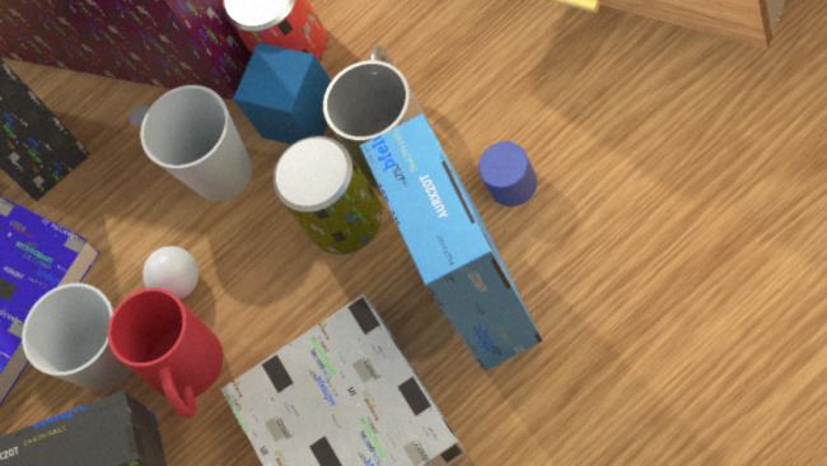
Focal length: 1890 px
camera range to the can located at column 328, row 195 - 1.7 meters
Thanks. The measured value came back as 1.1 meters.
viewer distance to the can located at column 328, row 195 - 1.1 meters
